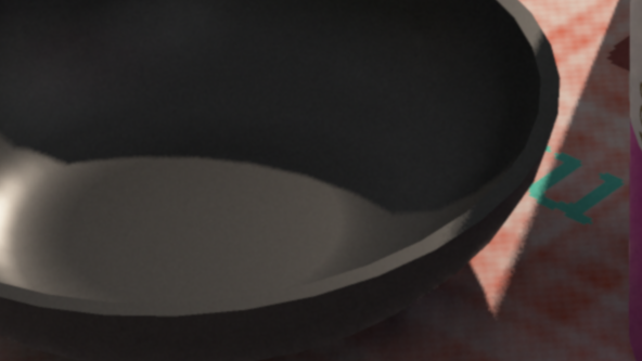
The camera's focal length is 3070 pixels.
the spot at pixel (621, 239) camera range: 48.6 centimetres
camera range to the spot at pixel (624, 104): 51.8 centimetres
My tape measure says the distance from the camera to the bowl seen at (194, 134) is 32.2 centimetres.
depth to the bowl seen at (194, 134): 32.2 centimetres
